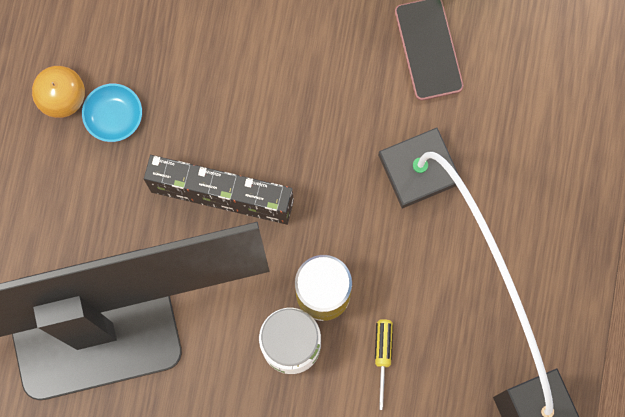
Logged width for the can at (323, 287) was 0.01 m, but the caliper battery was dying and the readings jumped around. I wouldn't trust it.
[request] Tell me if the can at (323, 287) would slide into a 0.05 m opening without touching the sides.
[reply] No
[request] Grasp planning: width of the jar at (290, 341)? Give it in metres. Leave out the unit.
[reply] 0.08
